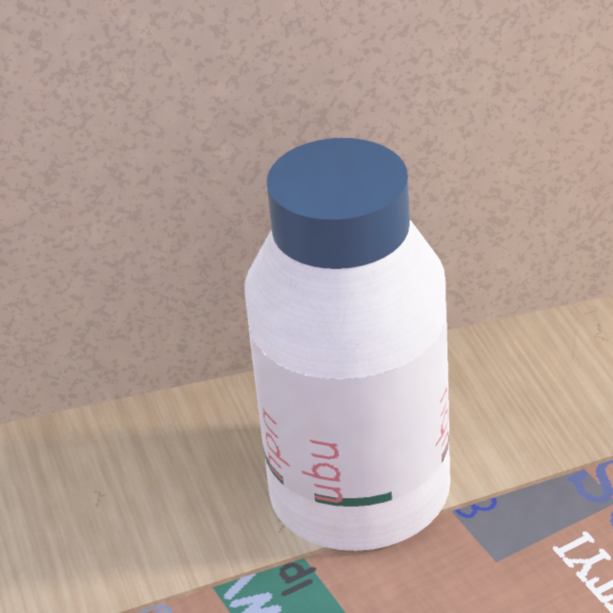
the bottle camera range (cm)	36
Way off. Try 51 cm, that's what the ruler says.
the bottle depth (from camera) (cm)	51
